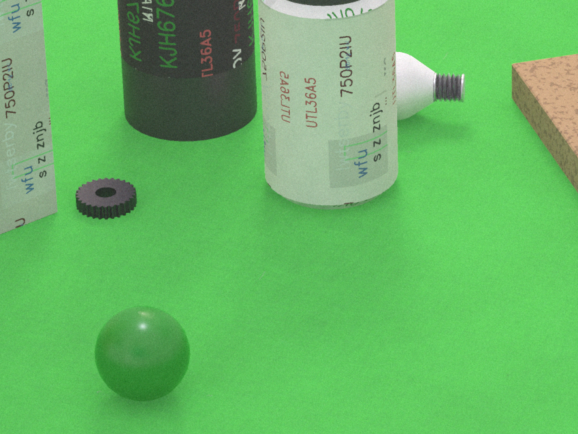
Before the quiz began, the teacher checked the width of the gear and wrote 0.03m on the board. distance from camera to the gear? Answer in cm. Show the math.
Actual size ≈ 3.0 cm (your figure)
Endpoints: (75, 201), (136, 196)
Apparent size = √((136 − 75)² + (201 − 196)²) = 61 px
Focal length ≈ 3440 px
Depth = focal length × actual size / apparent size = 3440 × 3.0 / 61 = 169.2 cm
